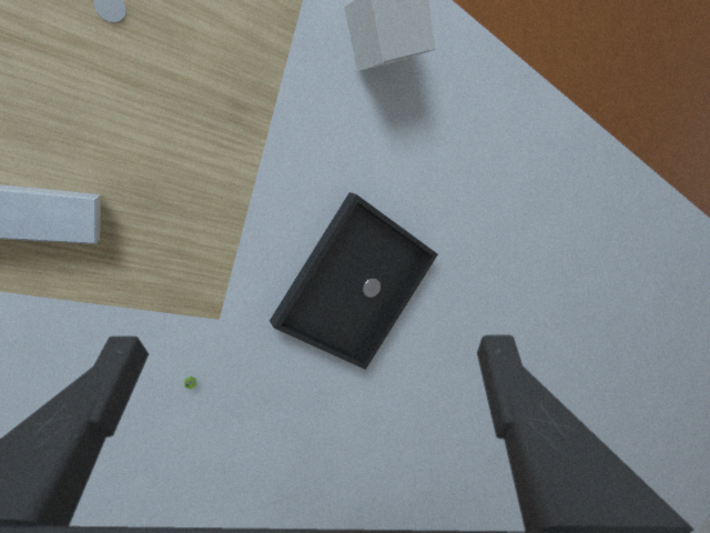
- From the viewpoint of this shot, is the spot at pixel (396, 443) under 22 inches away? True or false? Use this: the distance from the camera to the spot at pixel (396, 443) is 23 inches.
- False
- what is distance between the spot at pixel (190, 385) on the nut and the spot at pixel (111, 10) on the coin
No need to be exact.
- 14 inches
